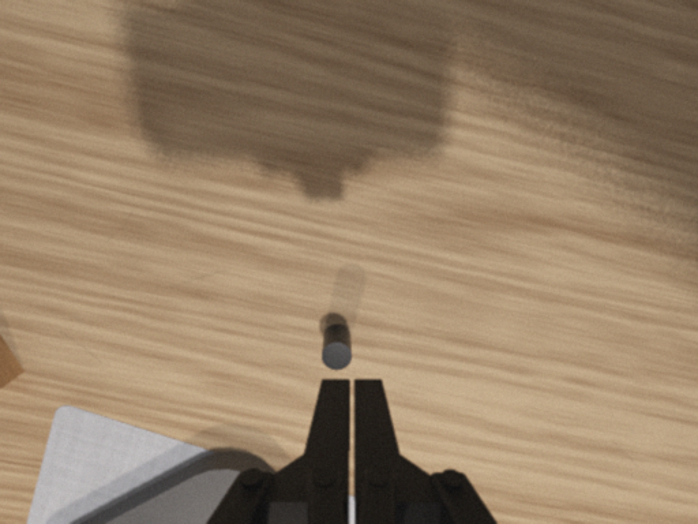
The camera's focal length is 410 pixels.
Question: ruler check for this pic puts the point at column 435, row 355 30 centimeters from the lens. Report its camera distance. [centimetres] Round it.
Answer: From what you told me, 30 centimeters.

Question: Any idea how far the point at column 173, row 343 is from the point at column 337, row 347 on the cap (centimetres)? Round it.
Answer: Straight line: 12 centimeters.

